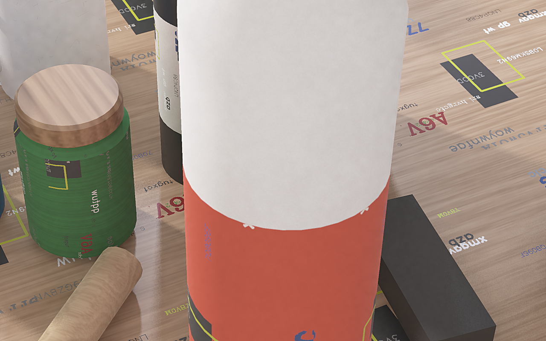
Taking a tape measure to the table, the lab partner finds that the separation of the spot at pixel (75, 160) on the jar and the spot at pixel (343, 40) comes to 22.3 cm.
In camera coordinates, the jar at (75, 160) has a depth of 58.4 cm.
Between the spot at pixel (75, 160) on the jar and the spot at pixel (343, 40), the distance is 22.3 cm.
